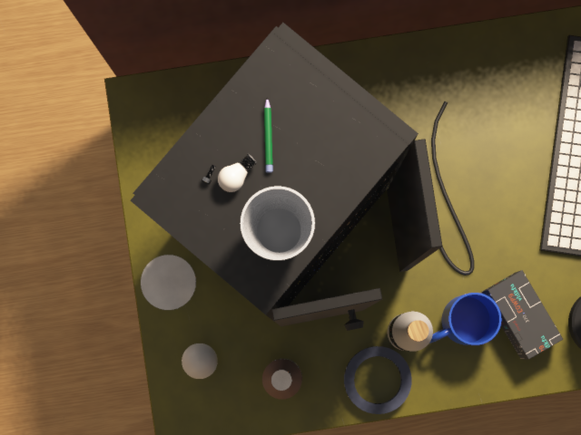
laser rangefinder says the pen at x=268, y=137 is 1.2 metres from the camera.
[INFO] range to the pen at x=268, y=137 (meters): 1.2
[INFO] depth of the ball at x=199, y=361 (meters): 1.5
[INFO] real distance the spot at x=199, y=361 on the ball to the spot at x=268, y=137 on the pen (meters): 0.4
